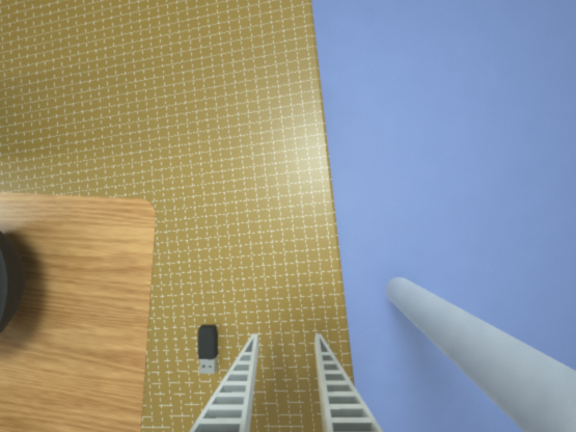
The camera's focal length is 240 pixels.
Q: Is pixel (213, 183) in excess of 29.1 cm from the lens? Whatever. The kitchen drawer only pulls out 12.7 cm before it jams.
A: No.
